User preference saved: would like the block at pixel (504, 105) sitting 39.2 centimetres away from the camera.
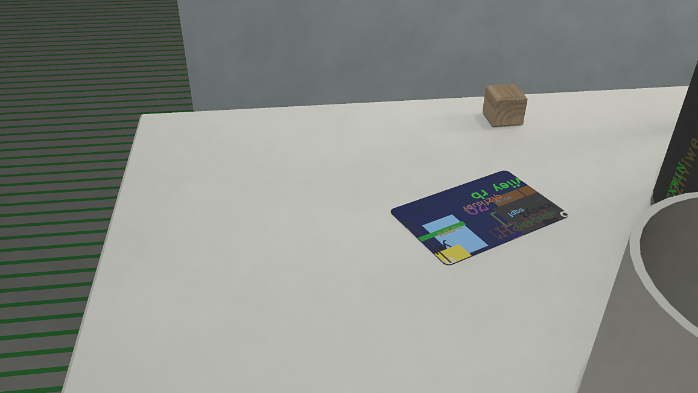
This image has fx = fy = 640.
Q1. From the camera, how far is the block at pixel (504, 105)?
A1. 42.9 centimetres

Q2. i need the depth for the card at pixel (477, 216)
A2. 35.4 centimetres

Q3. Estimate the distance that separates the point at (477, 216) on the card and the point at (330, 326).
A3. 11.4 centimetres

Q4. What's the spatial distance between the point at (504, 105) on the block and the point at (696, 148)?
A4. 13.7 centimetres

